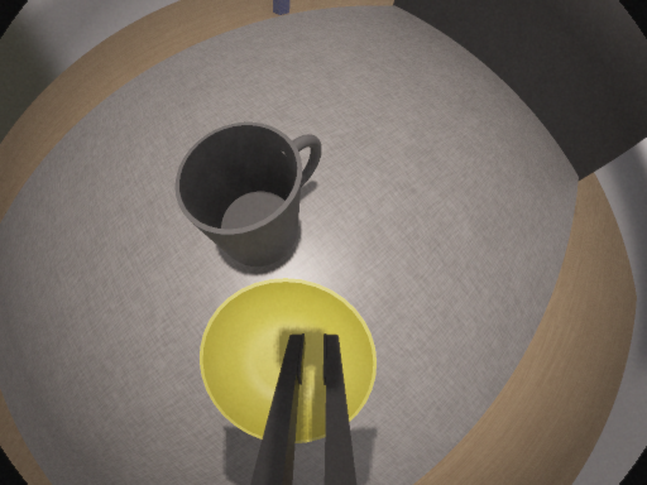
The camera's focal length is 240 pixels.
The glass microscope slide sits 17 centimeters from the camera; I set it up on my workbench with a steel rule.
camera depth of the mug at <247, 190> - 23 centimeters.
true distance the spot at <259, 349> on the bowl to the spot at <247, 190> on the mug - 16 centimeters.
